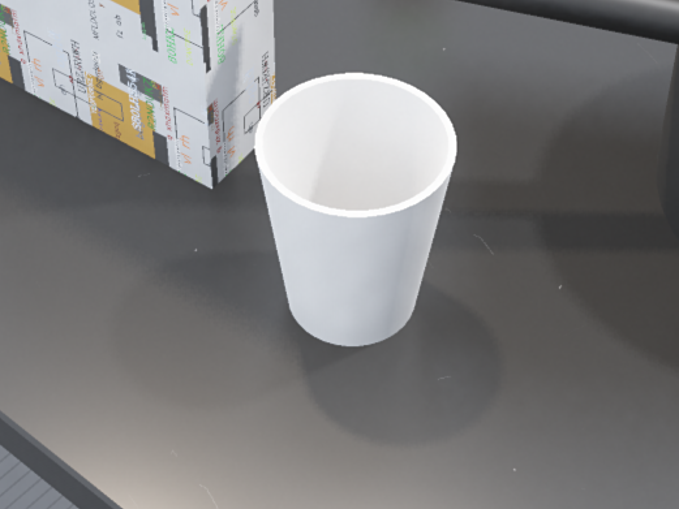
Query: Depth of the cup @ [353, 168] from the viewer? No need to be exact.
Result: 76 cm
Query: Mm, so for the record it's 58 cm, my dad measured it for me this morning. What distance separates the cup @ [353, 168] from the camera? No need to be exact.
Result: 58 cm
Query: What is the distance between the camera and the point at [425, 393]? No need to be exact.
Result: 57 cm
